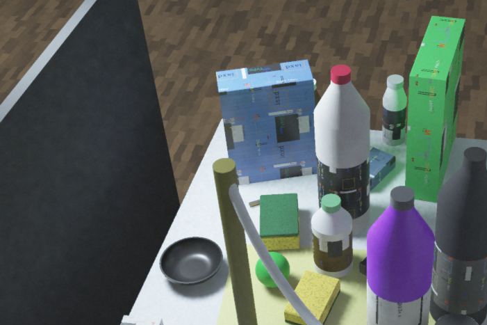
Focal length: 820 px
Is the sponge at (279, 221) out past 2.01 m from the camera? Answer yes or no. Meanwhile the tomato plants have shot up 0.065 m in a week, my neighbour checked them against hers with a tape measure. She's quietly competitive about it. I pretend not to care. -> no
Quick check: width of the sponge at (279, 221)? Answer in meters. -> about 0.06 m
